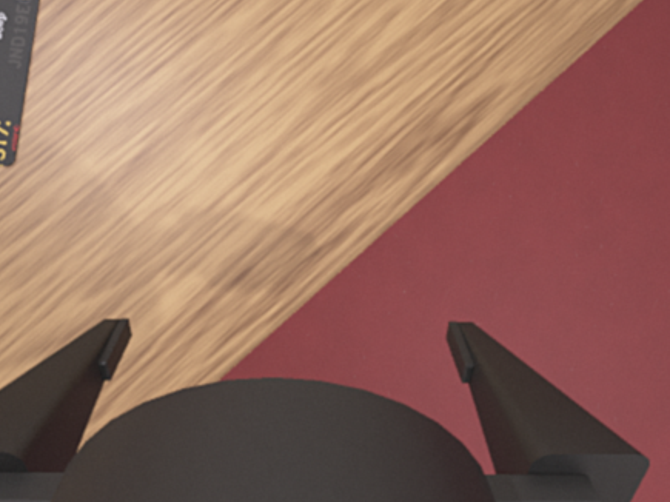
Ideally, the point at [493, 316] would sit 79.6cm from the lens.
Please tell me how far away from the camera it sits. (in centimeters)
About 107.6cm.
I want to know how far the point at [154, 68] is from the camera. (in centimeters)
It's about 18cm away.
